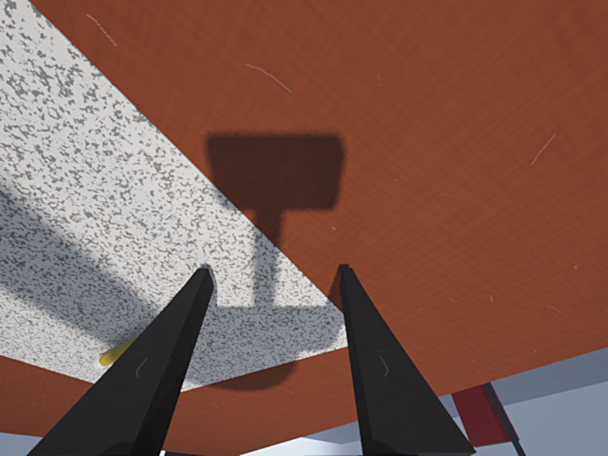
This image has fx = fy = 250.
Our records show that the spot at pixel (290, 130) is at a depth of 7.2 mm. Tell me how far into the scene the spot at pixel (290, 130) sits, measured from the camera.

7.2 mm can't be right. It looks like about 96 mm.

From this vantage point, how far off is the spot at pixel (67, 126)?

95 mm

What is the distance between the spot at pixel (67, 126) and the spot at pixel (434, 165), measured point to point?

146 mm

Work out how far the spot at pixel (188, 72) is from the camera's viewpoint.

84 mm

